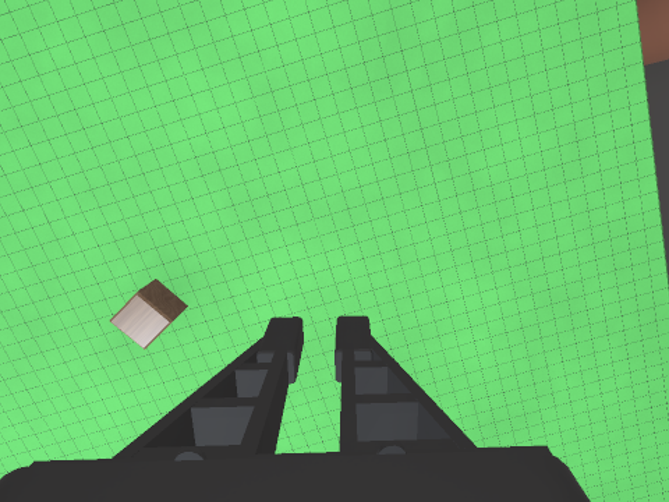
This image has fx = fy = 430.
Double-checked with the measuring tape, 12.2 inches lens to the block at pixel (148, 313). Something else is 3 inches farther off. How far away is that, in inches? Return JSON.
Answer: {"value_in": 15.2}
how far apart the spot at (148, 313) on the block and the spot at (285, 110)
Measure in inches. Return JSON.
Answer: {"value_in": 6.8}
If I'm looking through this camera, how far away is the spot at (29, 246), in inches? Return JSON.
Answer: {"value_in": 13.2}
